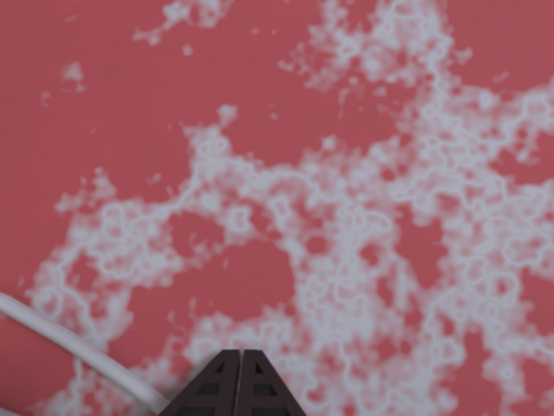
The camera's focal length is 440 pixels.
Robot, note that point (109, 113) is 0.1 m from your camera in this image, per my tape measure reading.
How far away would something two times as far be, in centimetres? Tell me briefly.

That comes to 20 centimeters.

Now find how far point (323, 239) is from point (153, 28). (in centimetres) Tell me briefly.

It comes to 6.2 centimeters.

